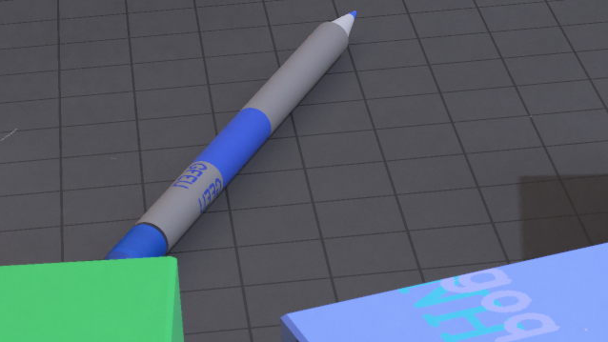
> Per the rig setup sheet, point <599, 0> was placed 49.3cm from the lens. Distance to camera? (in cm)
49.3
